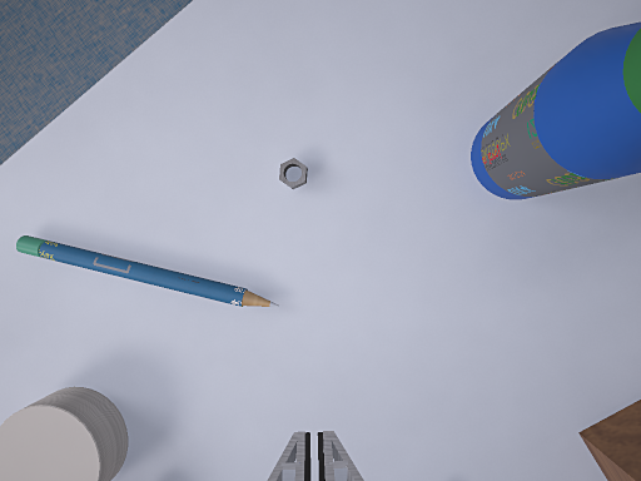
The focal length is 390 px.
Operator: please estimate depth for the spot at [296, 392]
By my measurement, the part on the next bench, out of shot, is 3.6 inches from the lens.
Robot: 7.7 inches
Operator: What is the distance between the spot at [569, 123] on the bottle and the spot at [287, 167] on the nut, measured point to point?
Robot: 4.7 inches
